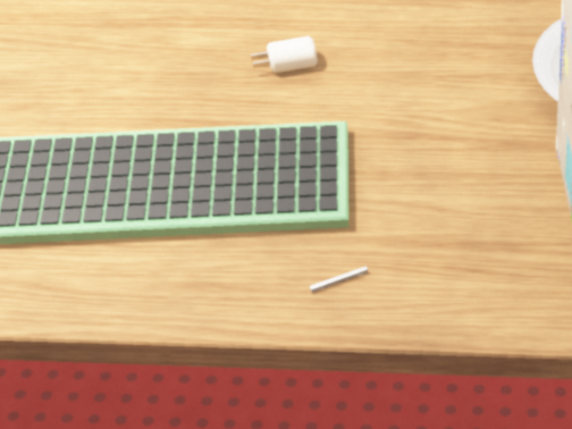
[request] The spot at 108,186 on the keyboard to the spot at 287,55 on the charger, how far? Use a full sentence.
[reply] Measured point to point, the spot at 108,186 on the keyboard and the spot at 287,55 on the charger are 23 centimetres apart.
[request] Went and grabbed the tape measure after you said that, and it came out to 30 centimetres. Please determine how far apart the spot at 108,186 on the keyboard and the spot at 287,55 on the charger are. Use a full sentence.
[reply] A straight line from the spot at 108,186 on the keyboard to the spot at 287,55 on the charger would be 30 centimetres long.
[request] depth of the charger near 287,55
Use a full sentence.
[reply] The camera depth at the charger near 287,55 is 205 centimetres.
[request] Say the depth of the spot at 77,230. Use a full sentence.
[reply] The range from the camera to the spot at 77,230 is 187 centimetres.
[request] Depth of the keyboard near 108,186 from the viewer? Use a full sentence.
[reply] Seen from the camera, the keyboard near 108,186 lies at a depth of 192 centimetres.
